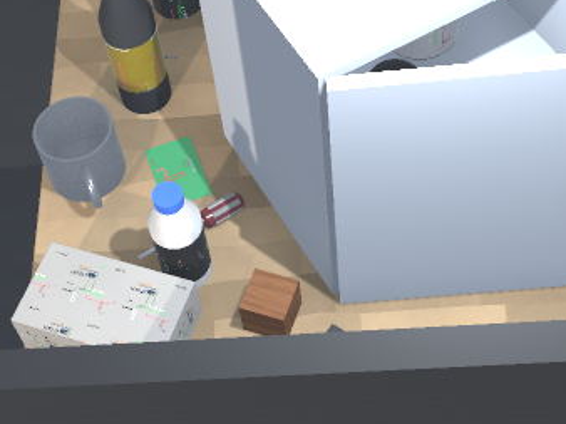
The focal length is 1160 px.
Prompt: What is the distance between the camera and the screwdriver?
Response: 1.225 metres

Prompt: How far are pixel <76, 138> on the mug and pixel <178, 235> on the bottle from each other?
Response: 0.258 metres

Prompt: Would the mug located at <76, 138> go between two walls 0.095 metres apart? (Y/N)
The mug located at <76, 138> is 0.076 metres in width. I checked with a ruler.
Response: Y

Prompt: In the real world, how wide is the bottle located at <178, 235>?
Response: 0.045 metres

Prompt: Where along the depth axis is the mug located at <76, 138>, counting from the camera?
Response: 1.225 metres

